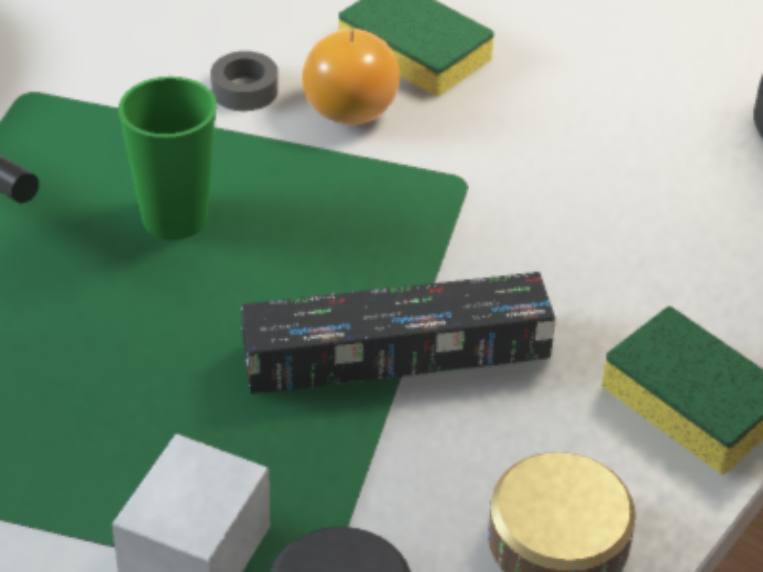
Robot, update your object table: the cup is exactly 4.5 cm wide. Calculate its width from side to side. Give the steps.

Real size ≈ 4.5 cm (from the question)
No estimate is needed, so the answer is 4.5 cm.
